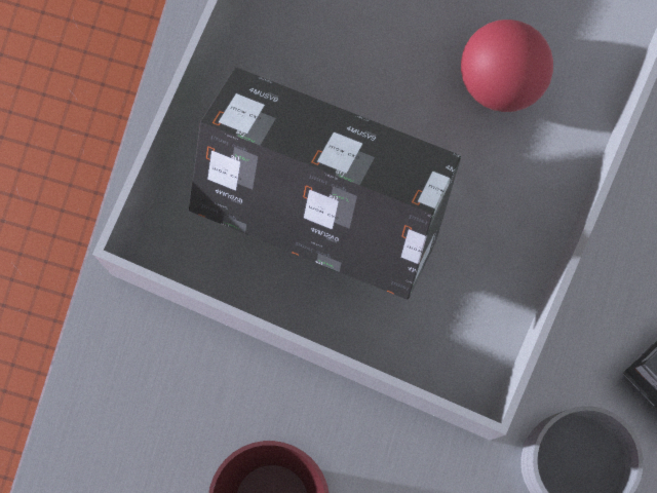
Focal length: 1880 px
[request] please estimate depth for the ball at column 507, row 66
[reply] About 1.33 meters.
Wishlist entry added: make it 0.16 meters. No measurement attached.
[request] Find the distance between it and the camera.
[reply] About 1.33 meters.
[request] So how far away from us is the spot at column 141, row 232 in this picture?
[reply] About 1.38 meters.
